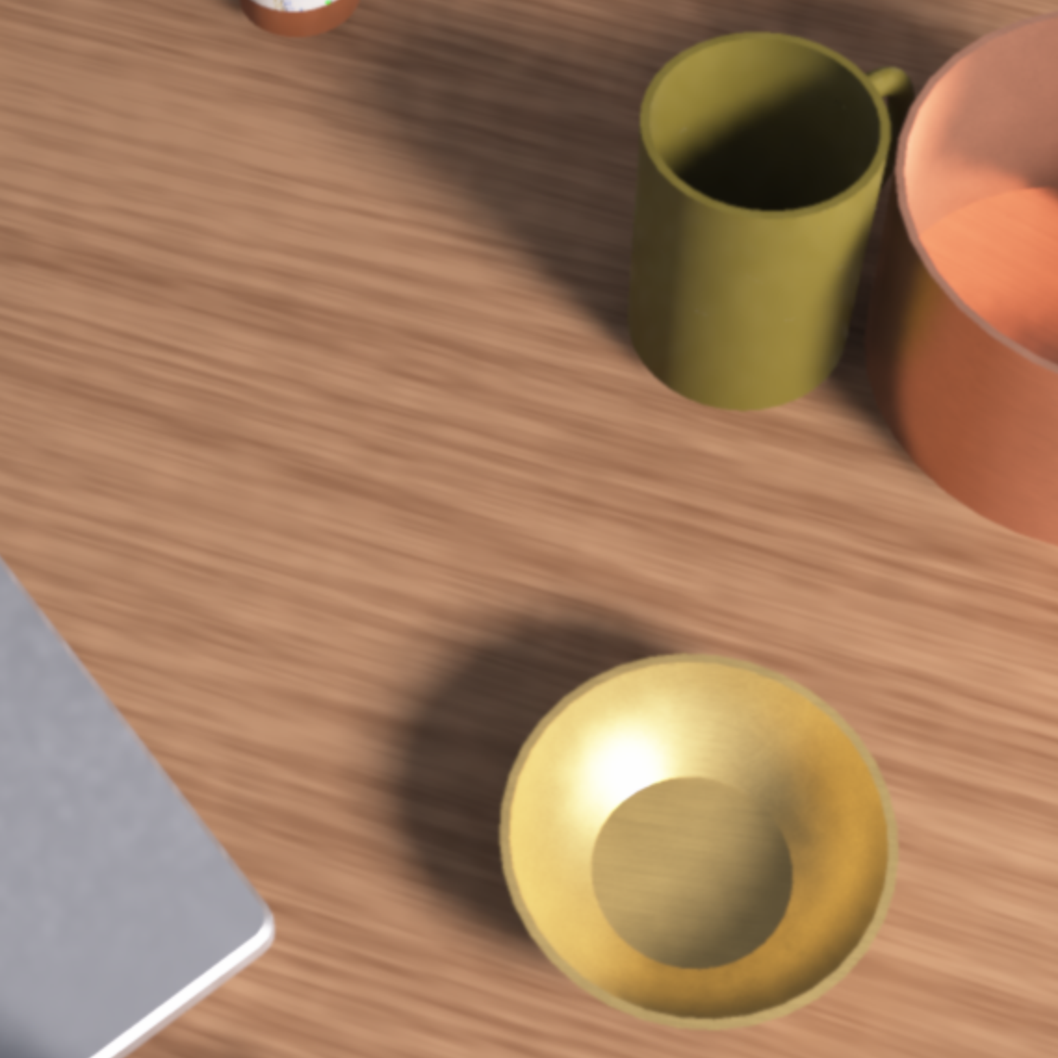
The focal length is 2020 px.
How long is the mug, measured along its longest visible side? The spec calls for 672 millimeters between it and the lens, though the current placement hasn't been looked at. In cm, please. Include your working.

Distance from the camera ~ 70.5 cm
Endpoints: (693, 400), (796, 37)
Size in the image = sqrt((796 - 693)**2 + (400 - 37)**2) = 377 px
True size = distance from the camera * size in the image / focal length = 70.5 * 377 / 2020 = 13.2 cm
